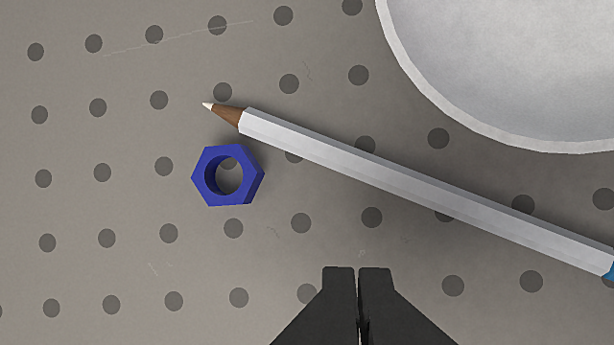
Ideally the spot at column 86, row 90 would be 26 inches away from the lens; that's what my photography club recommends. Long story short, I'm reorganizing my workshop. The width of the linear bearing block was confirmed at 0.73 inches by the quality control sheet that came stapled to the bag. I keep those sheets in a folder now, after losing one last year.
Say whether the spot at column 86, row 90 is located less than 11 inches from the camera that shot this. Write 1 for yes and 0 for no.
1
